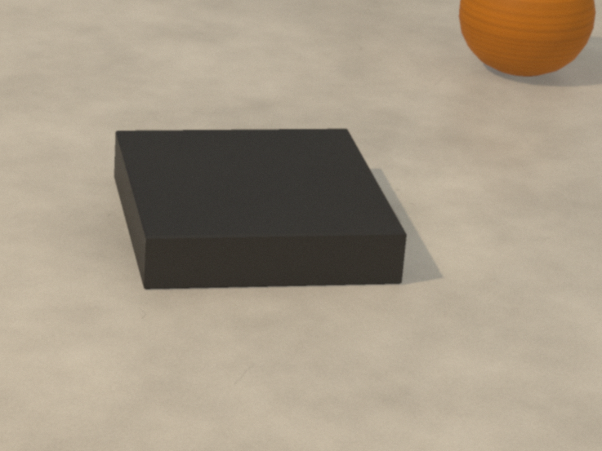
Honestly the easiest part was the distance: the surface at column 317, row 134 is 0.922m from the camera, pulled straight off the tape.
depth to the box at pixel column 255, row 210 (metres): 0.84
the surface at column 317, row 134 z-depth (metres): 0.922
